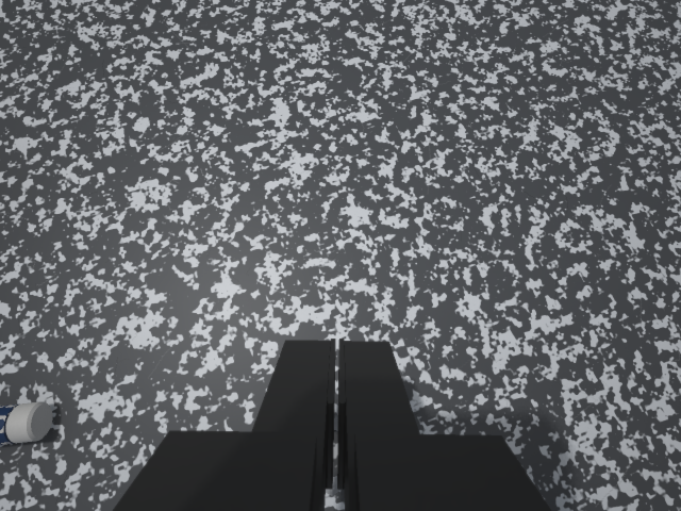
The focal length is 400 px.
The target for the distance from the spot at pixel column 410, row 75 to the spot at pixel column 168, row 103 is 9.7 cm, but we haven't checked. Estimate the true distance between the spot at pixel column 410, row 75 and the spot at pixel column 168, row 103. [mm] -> 134
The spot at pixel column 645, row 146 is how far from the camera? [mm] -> 217
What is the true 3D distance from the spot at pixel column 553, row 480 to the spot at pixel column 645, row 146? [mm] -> 178
